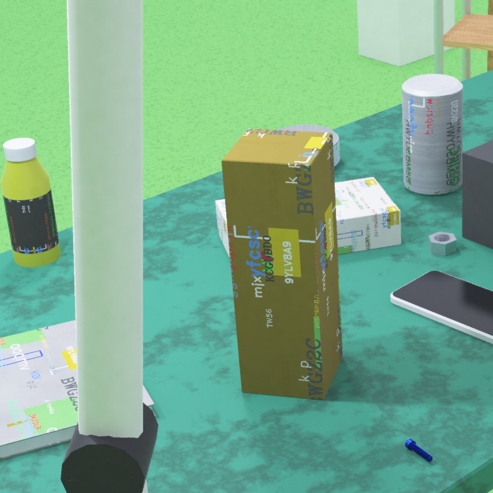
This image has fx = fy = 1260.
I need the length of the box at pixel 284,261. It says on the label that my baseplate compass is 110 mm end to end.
220 mm
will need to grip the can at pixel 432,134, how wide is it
64 mm
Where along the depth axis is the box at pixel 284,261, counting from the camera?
984 mm
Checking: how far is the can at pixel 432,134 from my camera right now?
1358 mm
